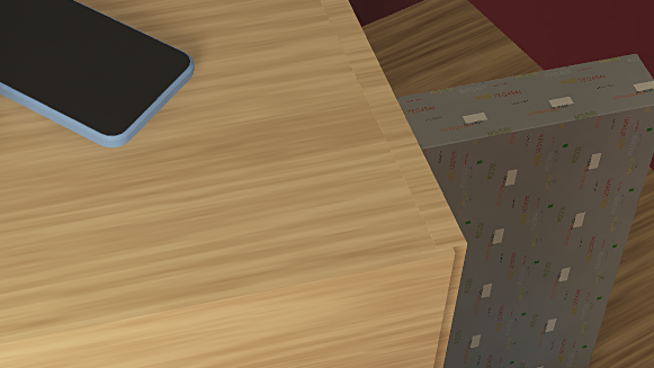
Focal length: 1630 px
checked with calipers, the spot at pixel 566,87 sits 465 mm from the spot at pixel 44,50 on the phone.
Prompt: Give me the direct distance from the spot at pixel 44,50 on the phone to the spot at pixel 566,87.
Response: 465 mm

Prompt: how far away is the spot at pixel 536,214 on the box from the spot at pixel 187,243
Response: 501 mm

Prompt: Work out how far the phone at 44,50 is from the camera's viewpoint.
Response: 935 mm

